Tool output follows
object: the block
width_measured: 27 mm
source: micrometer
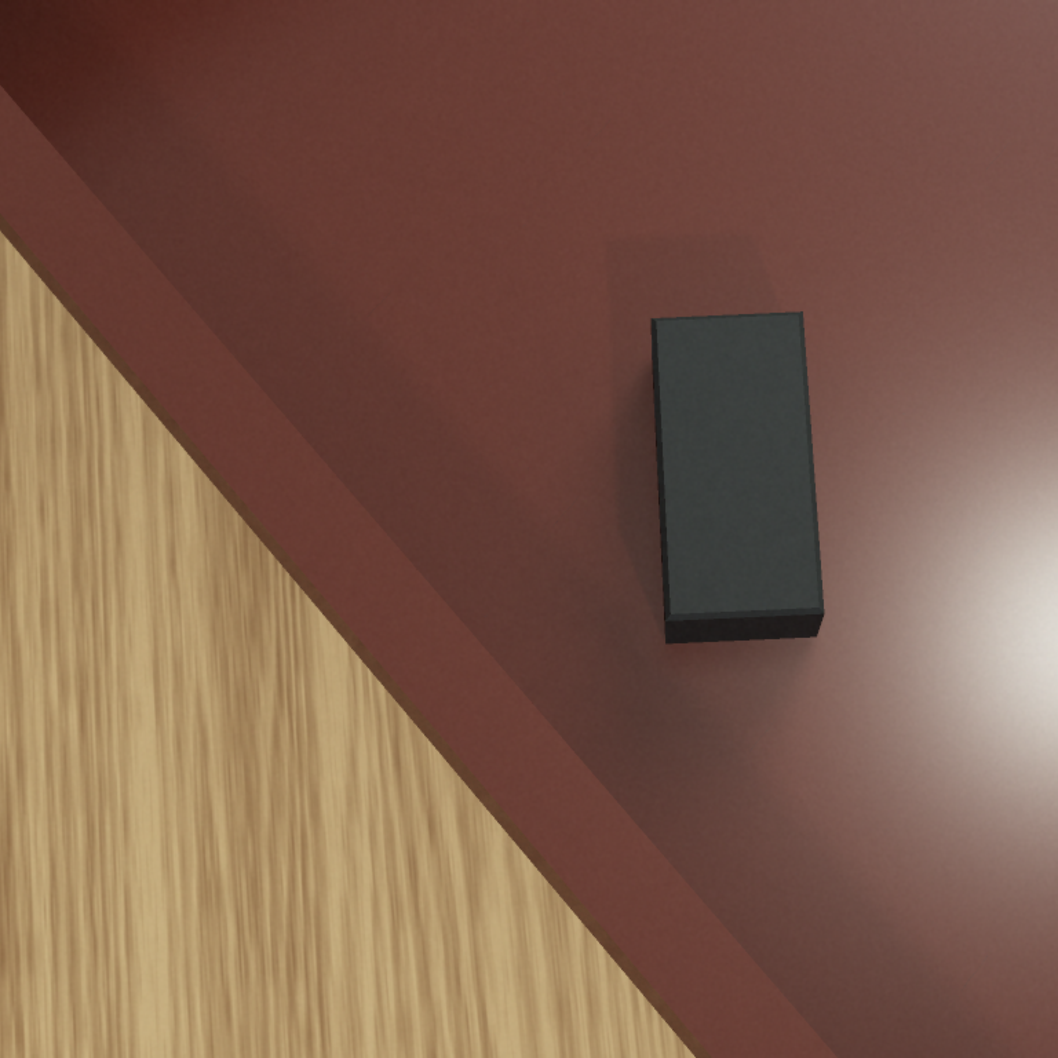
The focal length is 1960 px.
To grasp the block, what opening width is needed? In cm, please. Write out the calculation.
Real span = 2.7 cm, as given
Answer: 2.7 cm
